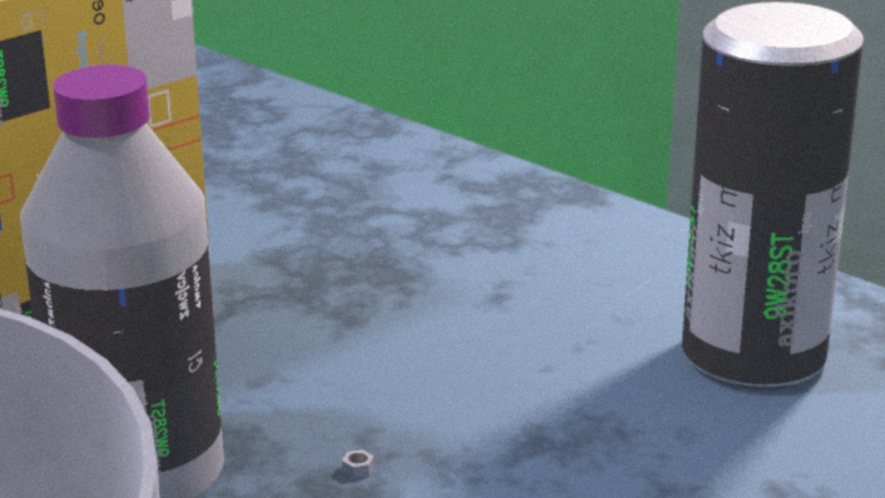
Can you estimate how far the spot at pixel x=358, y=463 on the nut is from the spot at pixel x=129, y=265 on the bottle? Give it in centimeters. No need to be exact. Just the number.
12
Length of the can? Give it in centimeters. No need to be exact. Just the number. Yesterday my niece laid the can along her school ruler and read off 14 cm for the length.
14
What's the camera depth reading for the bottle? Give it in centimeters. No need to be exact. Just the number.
55
